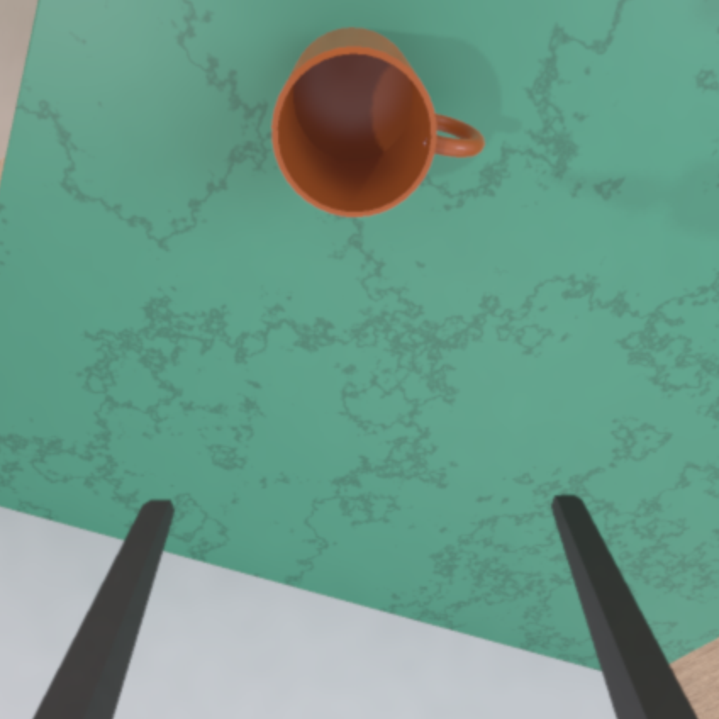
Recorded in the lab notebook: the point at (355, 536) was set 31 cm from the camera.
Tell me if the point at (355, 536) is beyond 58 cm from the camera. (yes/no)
No
